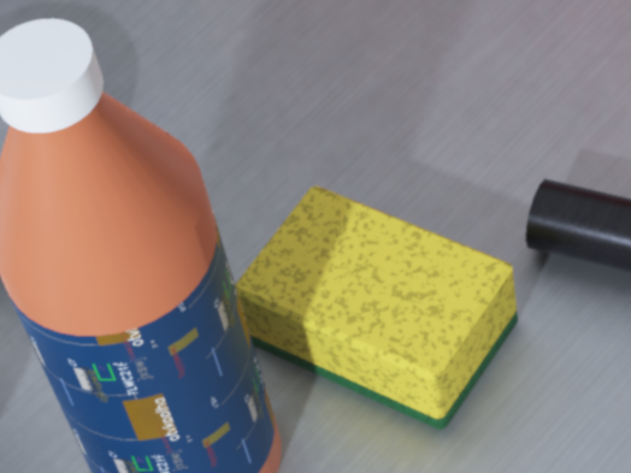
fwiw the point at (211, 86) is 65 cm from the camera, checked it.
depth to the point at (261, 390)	52.5 cm
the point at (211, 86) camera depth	65 cm
